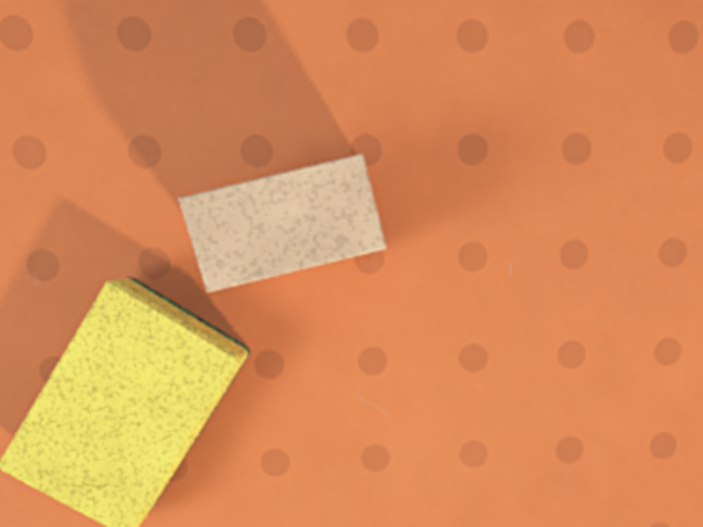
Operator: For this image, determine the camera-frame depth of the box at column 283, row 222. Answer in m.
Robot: 0.263 metres.
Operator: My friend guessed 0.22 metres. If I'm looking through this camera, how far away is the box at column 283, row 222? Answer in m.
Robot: 0.263 metres.
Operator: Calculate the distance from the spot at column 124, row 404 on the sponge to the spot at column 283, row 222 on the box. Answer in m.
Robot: 0.128 metres.
